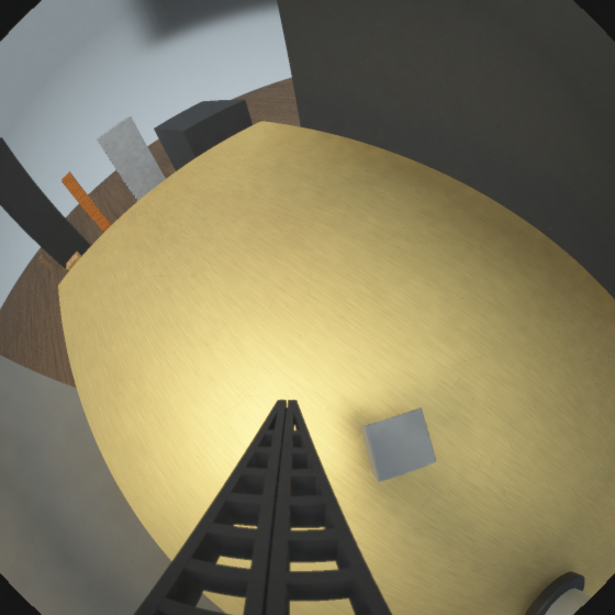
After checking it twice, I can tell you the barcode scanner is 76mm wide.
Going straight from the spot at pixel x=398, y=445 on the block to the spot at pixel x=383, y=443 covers 10mm.
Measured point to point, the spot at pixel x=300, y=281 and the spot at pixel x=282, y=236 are 72mm apart.
